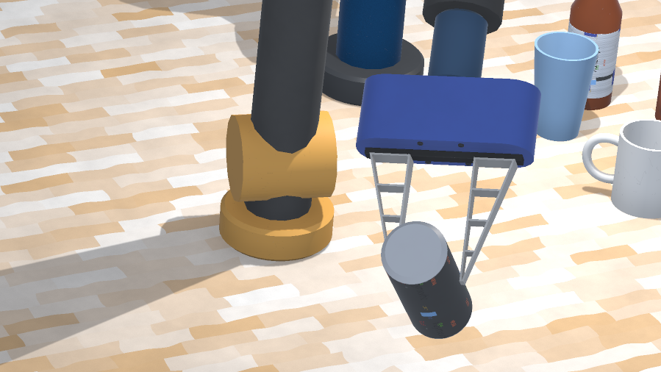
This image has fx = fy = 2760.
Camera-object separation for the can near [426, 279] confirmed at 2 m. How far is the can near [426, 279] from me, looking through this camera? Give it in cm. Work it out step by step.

Distance from the camera = 200.0 cm (as stated)
There's nothing to calculate: the depth is 200.0 cm.
